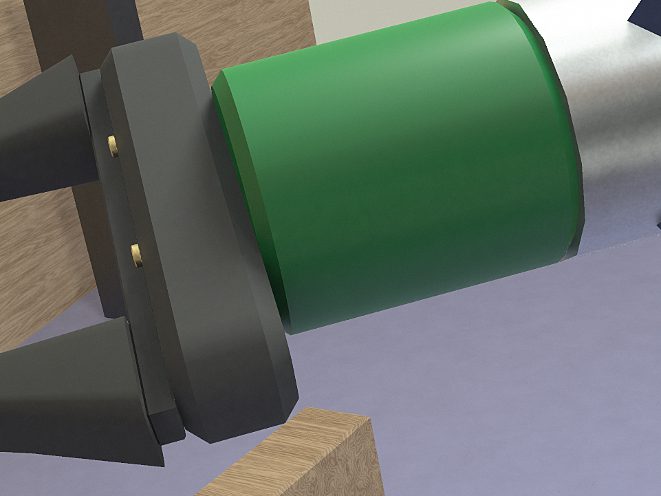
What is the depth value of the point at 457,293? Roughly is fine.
about 2.91 m
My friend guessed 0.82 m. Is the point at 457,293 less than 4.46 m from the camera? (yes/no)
yes
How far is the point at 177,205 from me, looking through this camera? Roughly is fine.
about 0.25 m
